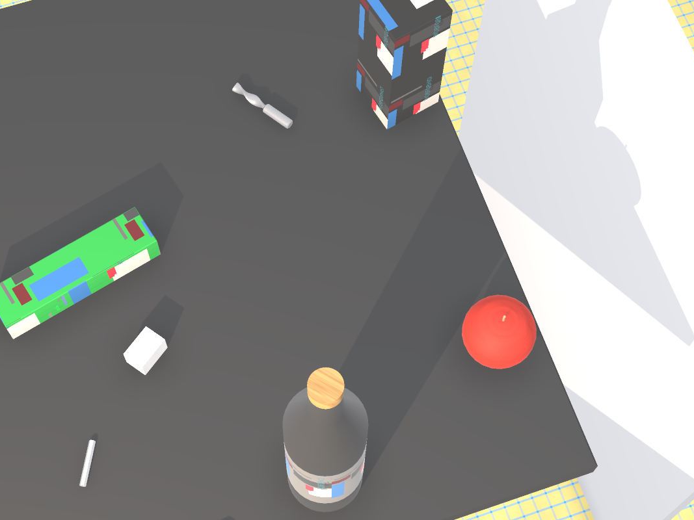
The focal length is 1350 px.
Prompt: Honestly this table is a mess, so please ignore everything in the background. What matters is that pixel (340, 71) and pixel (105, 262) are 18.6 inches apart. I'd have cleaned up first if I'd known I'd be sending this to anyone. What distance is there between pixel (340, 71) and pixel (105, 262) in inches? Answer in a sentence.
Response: As the crow flies, pixel (340, 71) to pixel (105, 262) is 18.6 inches.

